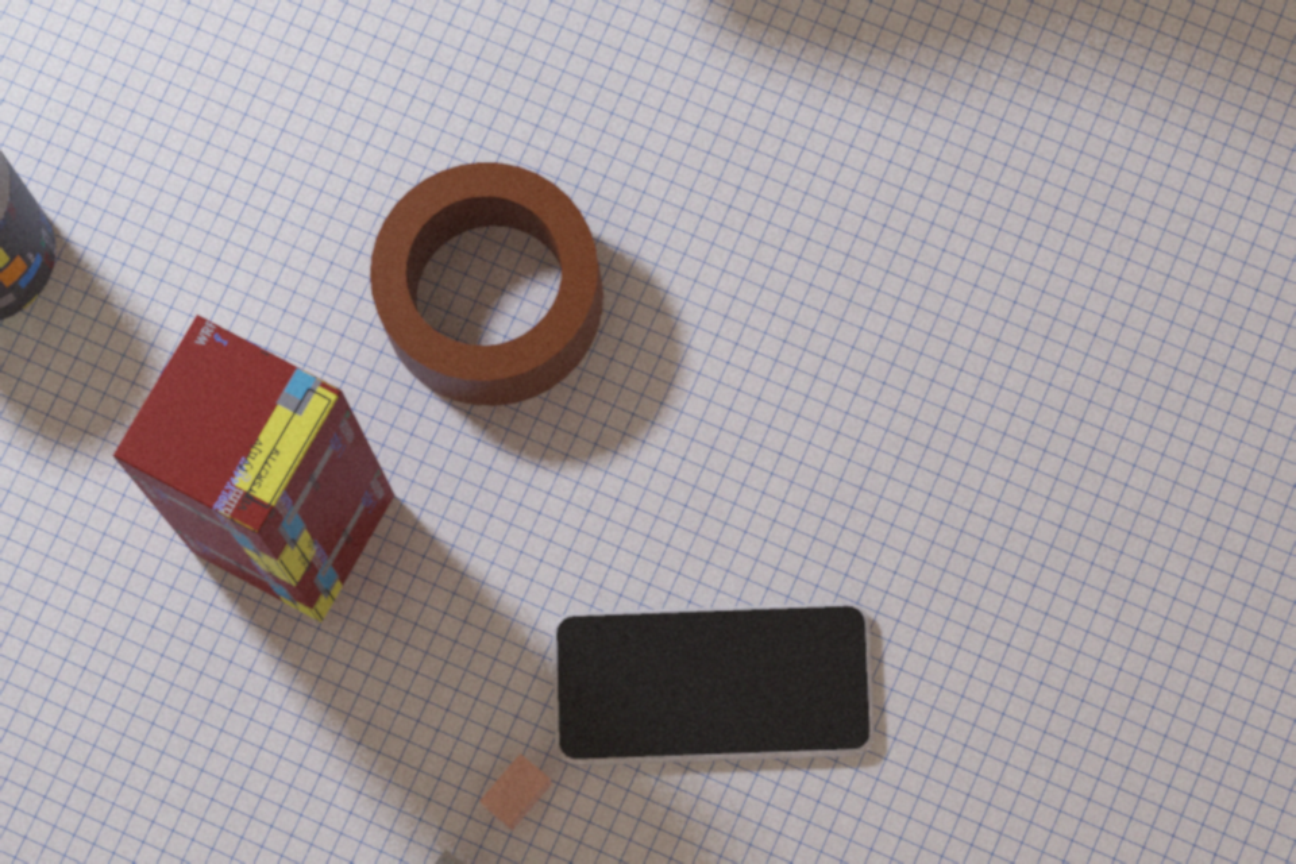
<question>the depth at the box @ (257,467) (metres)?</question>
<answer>The camera is 1.45 m from the box @ (257,467).</answer>
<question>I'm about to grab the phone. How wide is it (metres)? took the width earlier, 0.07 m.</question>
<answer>0.07 m wide.</answer>
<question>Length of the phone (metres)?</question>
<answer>It's 0.14 m long.</answer>
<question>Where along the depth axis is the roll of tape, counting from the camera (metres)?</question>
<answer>The camera is 1.56 m from the roll of tape.</answer>
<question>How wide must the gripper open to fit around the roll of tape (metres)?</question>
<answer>0.1 m</answer>
